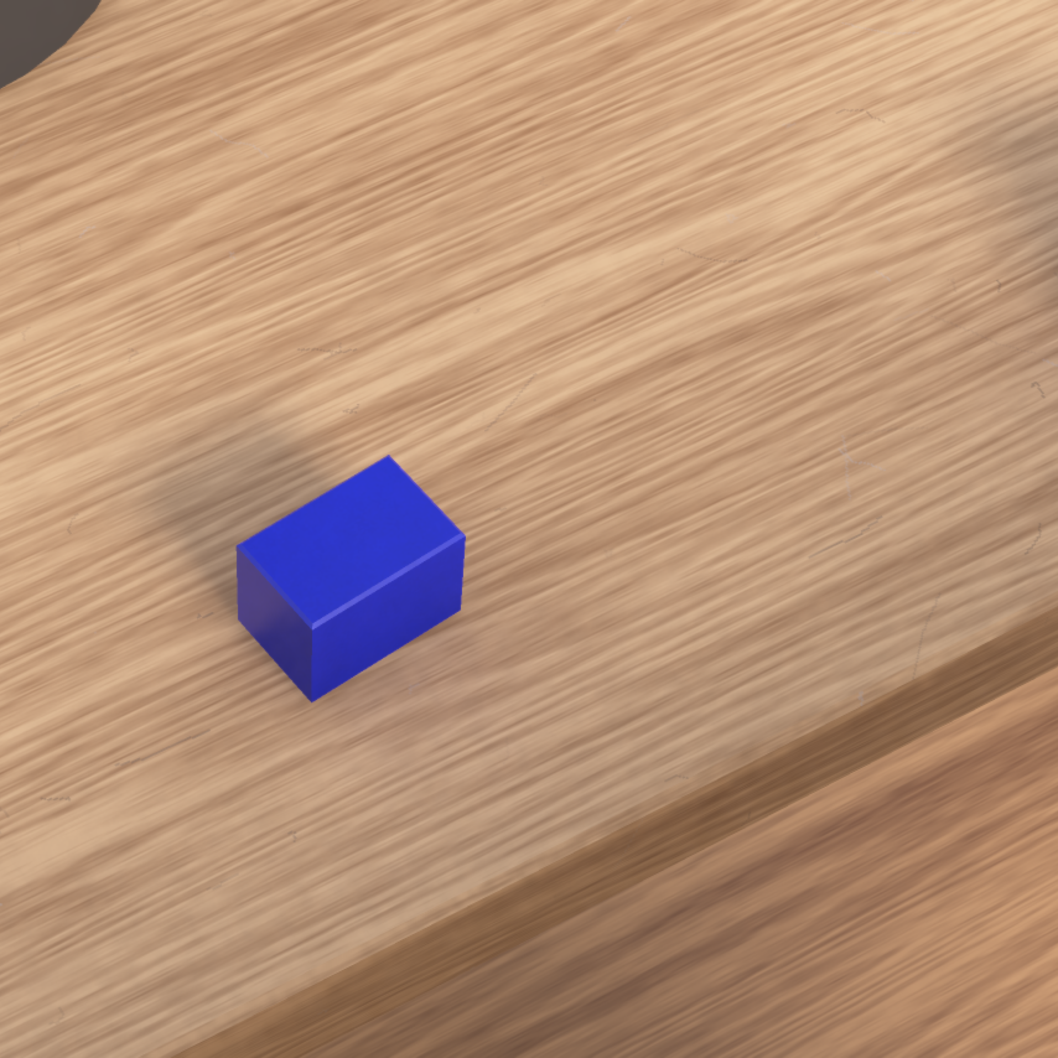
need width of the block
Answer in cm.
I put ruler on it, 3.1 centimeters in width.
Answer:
3.1 centimeters.
